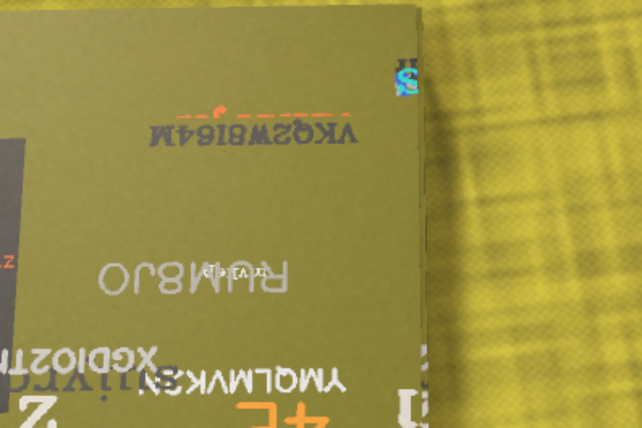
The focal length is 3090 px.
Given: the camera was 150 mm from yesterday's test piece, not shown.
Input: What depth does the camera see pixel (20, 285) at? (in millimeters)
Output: 525 mm
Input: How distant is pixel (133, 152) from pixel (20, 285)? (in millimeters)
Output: 32 mm
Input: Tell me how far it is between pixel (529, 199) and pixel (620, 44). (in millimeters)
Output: 38 mm
